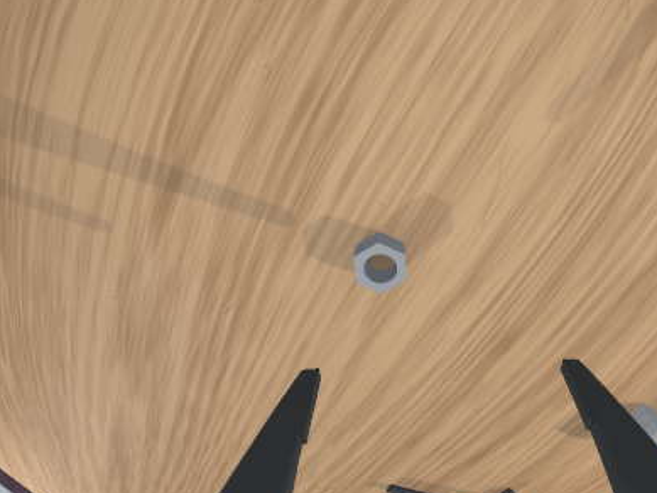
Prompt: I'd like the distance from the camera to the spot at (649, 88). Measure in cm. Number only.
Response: 11.1

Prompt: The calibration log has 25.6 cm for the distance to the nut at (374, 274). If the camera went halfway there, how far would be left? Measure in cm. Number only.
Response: 12.8

